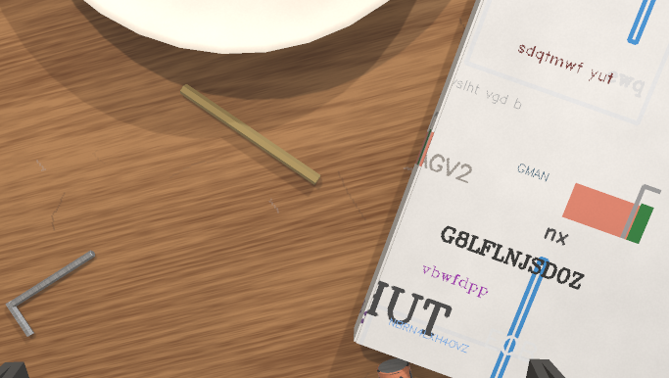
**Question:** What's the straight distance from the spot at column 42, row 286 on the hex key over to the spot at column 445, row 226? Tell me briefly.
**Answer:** roughly 18cm

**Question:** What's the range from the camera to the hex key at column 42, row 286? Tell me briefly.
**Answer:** The camera is 24.5cm from the hex key at column 42, row 286.

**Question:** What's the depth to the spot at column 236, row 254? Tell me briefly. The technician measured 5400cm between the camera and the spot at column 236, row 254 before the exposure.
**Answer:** 5400cm can't be right. It looks like about 24.2cm.

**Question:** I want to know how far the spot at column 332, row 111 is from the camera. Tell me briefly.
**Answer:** About 23.4cm.

